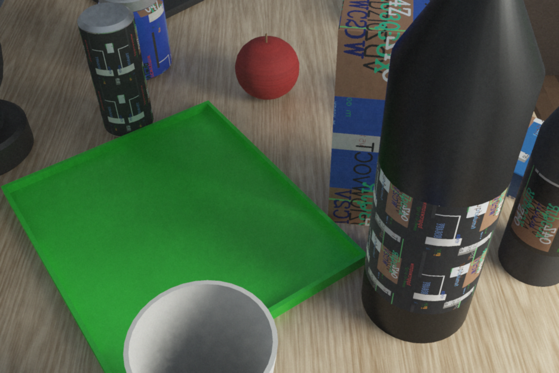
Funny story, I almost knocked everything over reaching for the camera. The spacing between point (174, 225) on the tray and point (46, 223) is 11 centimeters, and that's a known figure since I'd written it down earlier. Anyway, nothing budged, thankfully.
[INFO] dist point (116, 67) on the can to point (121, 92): 2.8 centimeters
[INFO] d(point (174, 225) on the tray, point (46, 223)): 11 centimeters
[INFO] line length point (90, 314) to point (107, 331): 2.1 centimeters
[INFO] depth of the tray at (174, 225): 55.2 centimeters
